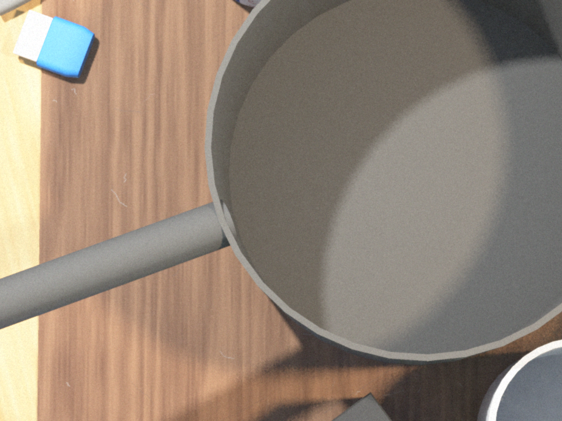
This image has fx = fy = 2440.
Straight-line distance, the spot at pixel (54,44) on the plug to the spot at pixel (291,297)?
176 millimetres.
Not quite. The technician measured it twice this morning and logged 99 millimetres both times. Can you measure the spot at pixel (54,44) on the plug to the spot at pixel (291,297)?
99 millimetres.
